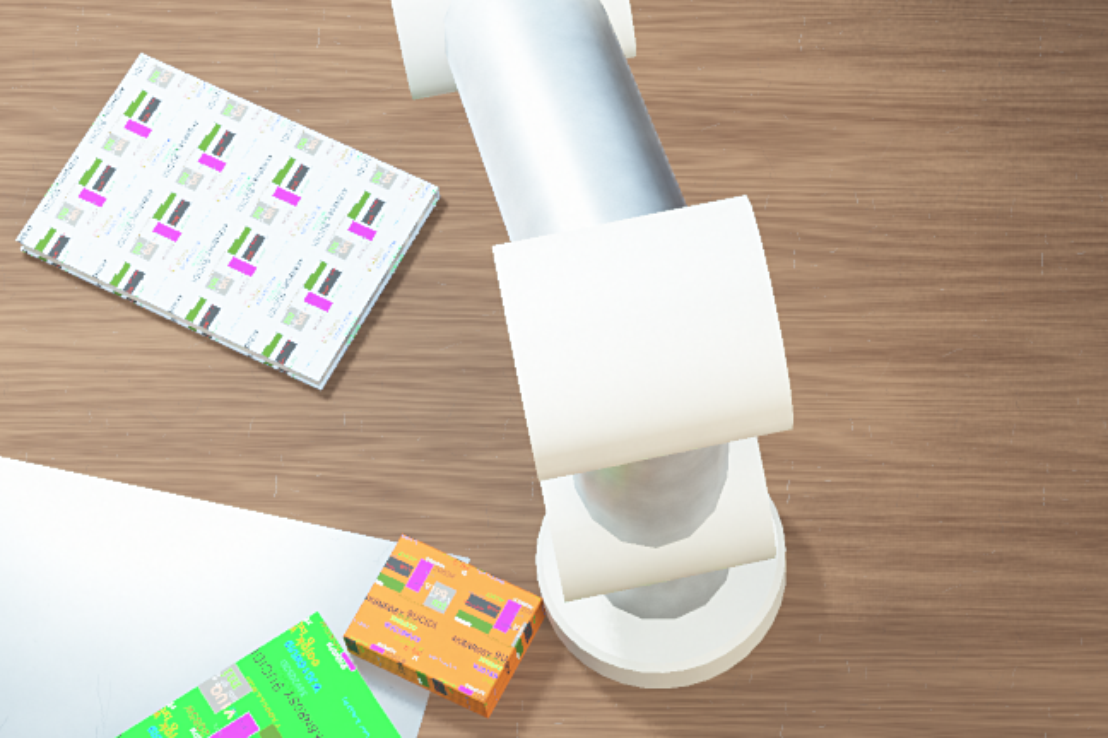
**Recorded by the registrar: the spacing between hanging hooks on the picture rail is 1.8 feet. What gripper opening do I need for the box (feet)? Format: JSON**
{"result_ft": 0.3}

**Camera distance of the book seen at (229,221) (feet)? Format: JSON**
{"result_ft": 7.7}

